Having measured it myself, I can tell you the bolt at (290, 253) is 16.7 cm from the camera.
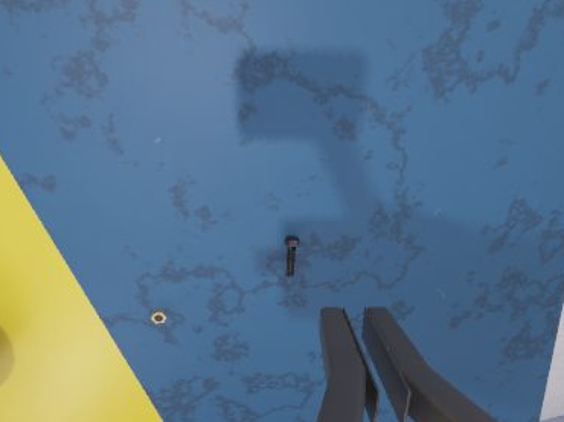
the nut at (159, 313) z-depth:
17.1 cm.
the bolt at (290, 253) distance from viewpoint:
16.7 cm.
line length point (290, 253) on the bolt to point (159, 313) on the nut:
7.9 cm.
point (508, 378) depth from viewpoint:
24.8 cm.
